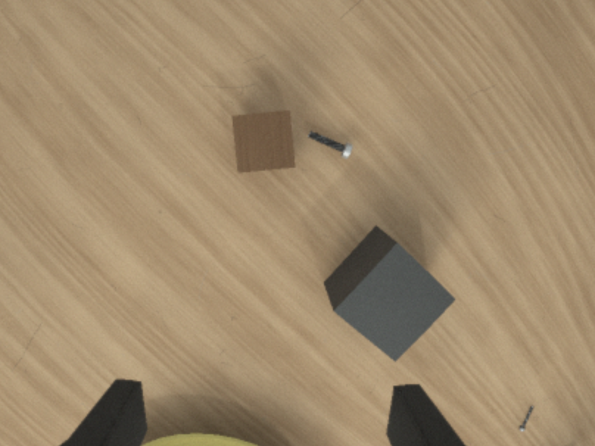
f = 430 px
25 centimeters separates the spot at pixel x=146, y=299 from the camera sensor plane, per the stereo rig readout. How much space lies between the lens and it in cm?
25
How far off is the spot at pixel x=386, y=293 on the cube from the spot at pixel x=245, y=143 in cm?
10.1
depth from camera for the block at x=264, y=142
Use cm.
21
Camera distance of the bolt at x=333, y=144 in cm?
23.3
